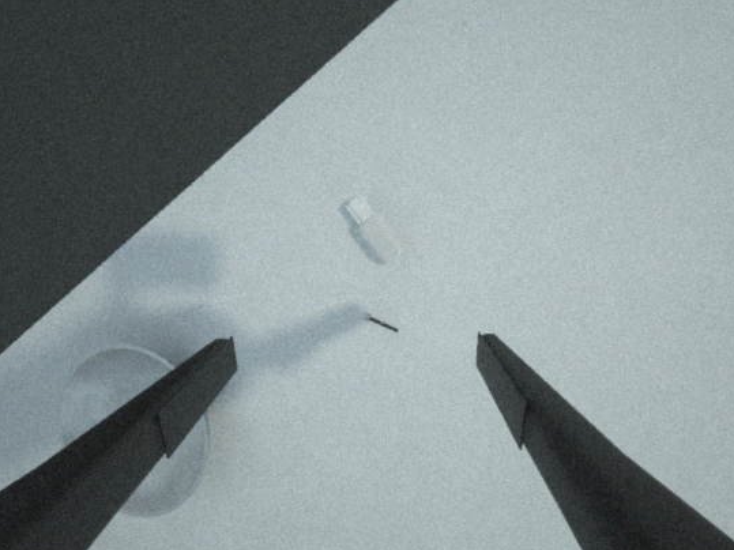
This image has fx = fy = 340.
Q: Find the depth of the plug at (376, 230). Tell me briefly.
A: The camera depth at the plug at (376, 230) is 20.3 centimetres.
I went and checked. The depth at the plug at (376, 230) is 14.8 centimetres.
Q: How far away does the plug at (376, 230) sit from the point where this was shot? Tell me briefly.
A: The depth of the plug at (376, 230) is 14.8 centimetres.
